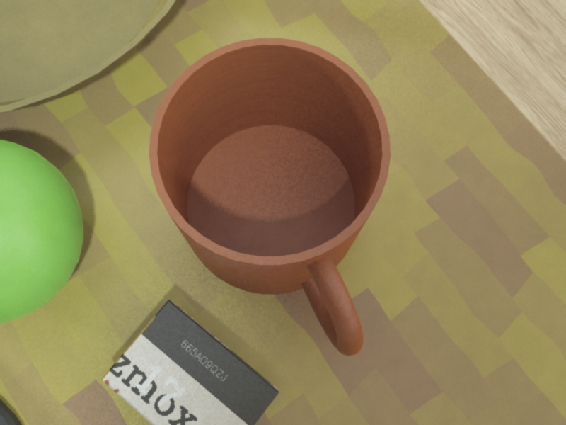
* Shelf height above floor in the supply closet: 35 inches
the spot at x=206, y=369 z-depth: 10 inches
